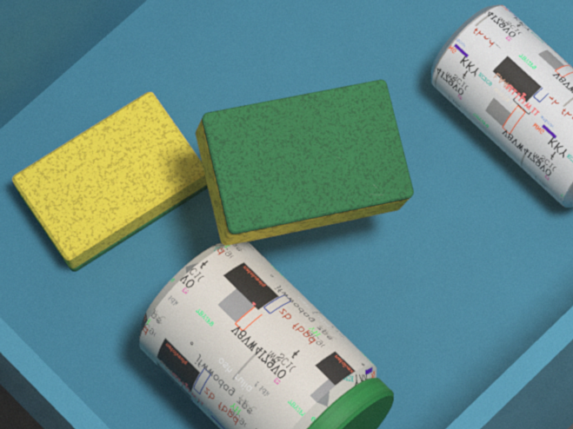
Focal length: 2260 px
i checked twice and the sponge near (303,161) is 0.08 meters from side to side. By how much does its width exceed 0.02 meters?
It works out to 0.06 meters.
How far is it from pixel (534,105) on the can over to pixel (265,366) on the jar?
Straight line: 0.24 meters.
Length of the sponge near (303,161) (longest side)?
0.12 meters.
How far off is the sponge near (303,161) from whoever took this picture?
1.36 meters.
